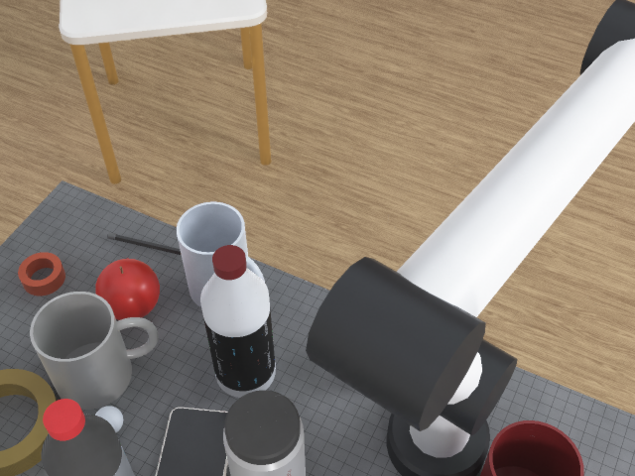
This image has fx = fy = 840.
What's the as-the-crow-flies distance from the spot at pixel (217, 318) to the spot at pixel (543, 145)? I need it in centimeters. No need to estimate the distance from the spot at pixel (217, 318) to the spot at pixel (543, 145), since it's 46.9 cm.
46.9 cm
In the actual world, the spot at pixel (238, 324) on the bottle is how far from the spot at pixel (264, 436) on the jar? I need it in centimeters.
Approximately 16.9 cm
